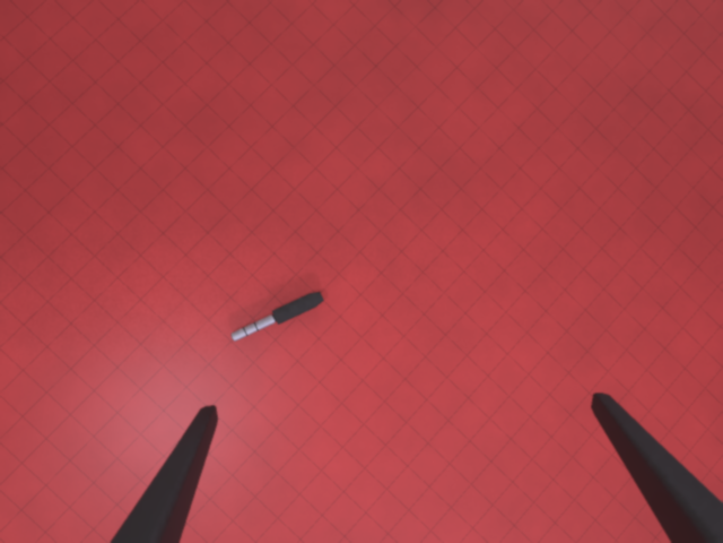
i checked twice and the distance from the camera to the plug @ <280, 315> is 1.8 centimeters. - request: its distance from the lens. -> 1.8 centimeters can't be right. It looks like about 34 centimeters.
